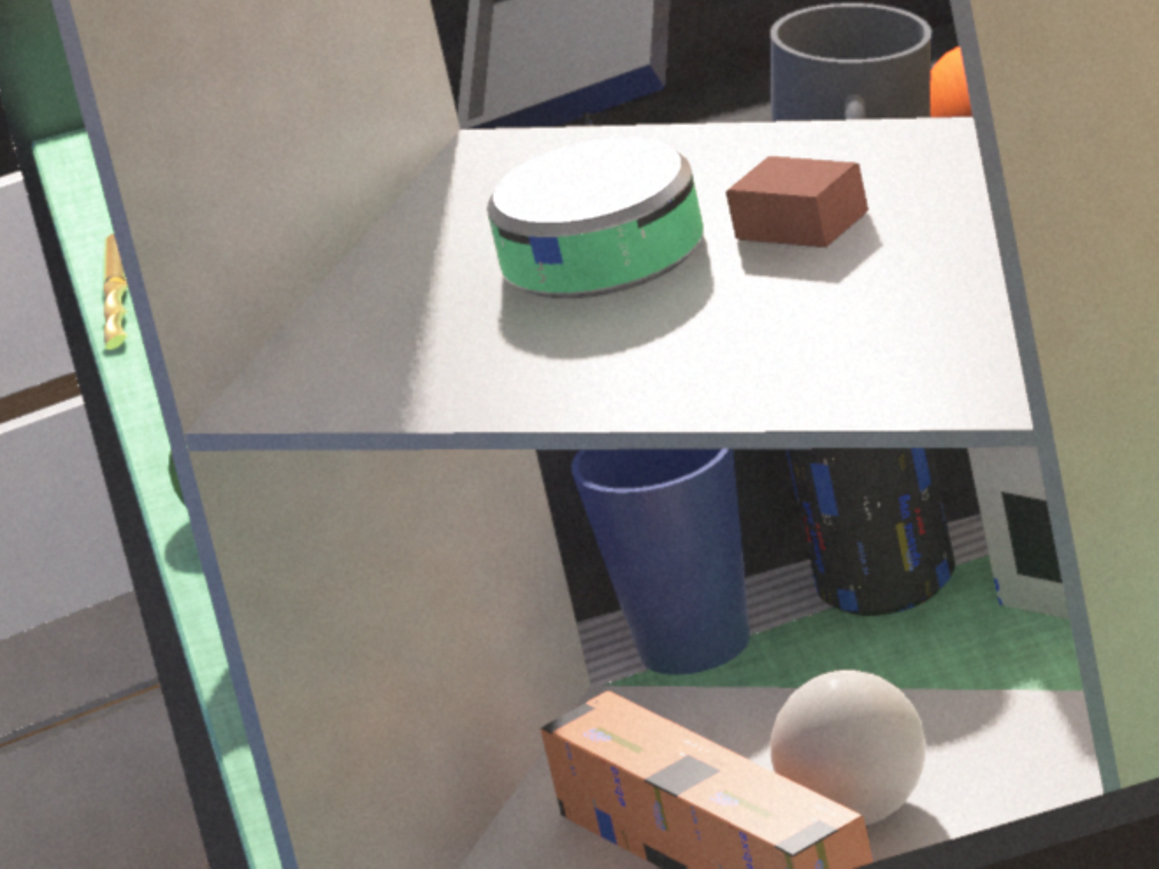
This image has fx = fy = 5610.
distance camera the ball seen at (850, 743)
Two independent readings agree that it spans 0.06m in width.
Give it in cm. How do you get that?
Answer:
True size ≈ 6.0 cm (as stated)
Edges: (787, 702), (918, 776)
Size in the image = √((918 − 787)² + (776 − 702)²) = 150 px
Depth = focal length × true size ÷ size in the image = 5610 × 6.0 ÷ 150 = 224.4 cm
